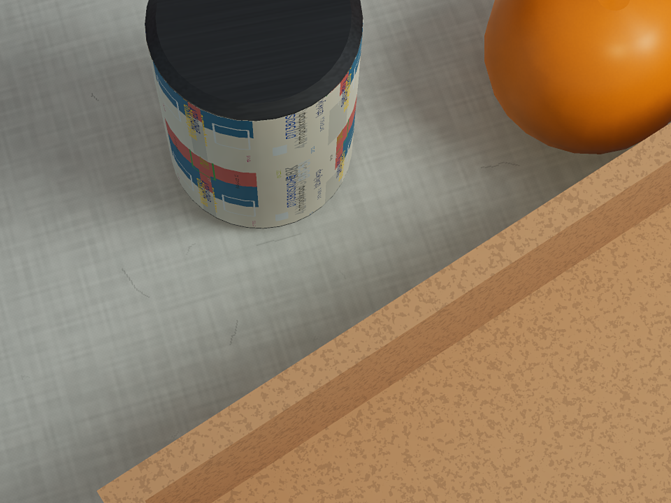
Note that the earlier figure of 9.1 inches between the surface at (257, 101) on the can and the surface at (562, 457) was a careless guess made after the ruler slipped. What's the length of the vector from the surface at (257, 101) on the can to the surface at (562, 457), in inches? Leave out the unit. 7.2
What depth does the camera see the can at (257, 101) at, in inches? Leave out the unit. 18
